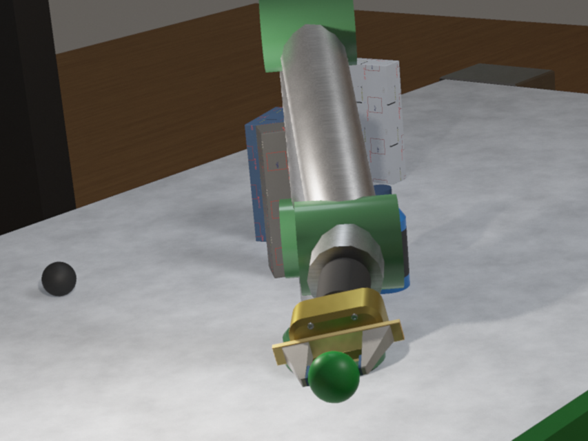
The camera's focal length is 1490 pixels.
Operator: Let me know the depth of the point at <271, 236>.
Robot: about 181 cm
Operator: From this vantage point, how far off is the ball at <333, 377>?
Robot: about 105 cm
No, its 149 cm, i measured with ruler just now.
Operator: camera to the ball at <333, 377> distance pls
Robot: 149 cm
